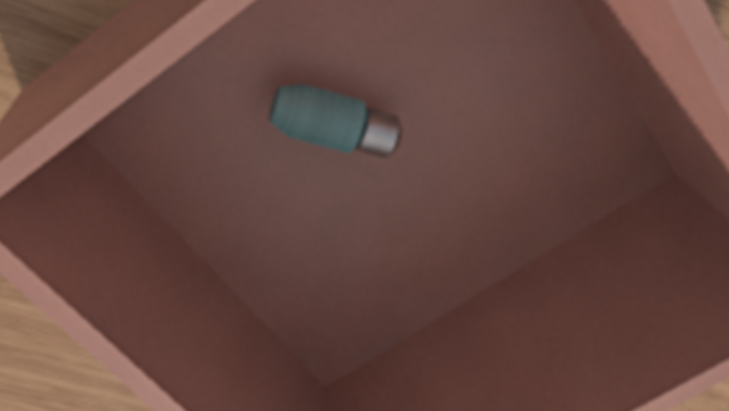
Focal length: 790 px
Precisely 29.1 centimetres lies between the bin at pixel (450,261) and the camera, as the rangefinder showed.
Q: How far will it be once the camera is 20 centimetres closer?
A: 9.1 centimetres
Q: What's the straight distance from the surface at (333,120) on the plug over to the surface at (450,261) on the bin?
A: approximately 8 centimetres
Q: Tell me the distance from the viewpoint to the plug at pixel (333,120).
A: approximately 23.9 centimetres
